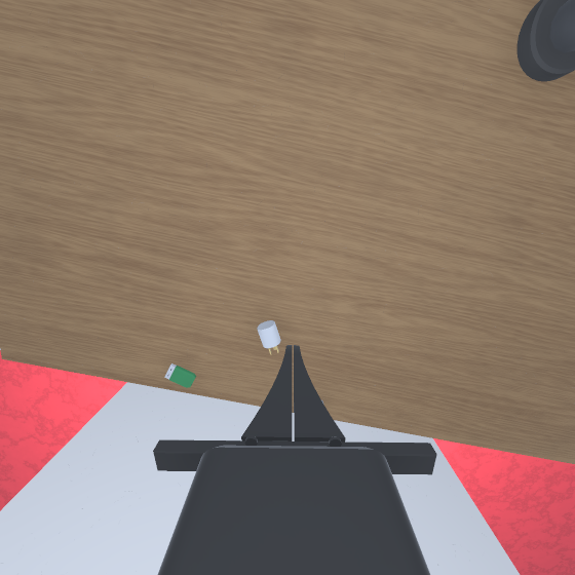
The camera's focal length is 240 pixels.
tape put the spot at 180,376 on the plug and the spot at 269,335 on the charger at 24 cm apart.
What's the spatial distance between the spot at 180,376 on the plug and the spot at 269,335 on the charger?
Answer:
The spot at 180,376 on the plug and the spot at 269,335 on the charger are 24 cm apart.
